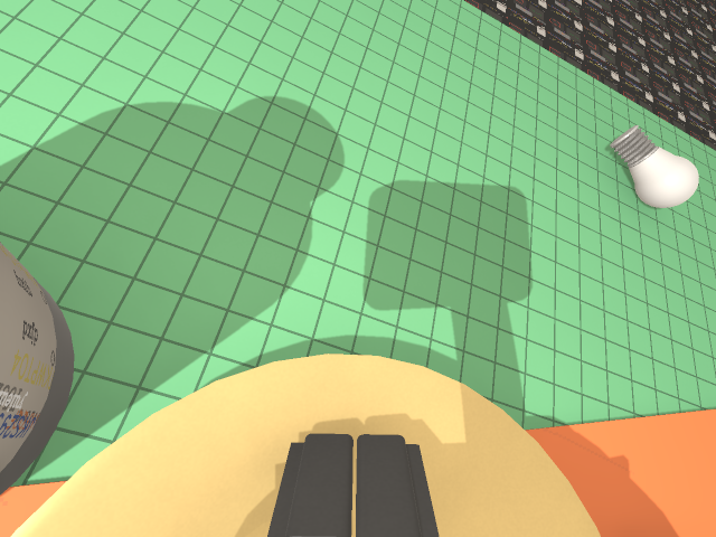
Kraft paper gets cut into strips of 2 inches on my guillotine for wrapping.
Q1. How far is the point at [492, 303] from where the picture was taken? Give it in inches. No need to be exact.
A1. 6 inches

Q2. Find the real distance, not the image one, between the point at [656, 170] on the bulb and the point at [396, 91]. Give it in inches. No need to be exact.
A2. 5 inches

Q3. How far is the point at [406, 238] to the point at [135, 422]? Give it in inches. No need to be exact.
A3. 4 inches

